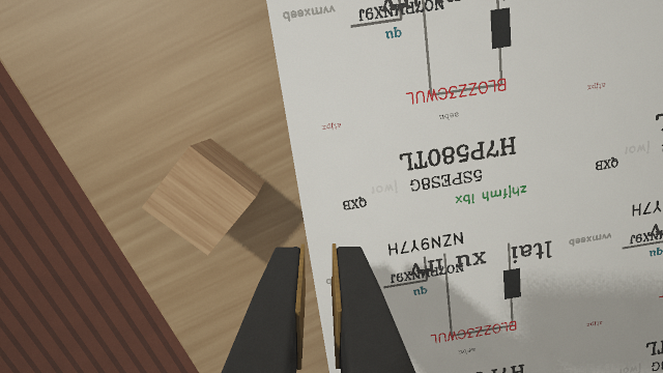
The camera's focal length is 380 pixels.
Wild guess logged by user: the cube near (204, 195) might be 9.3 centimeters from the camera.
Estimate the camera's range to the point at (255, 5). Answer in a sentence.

The distance from the camera to the point at (255, 5) is 14 centimeters.

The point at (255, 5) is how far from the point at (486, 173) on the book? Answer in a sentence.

The segment joining the point at (486, 173) on the book and the point at (255, 5) has a length of 10.7 centimeters.

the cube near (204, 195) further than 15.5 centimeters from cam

no

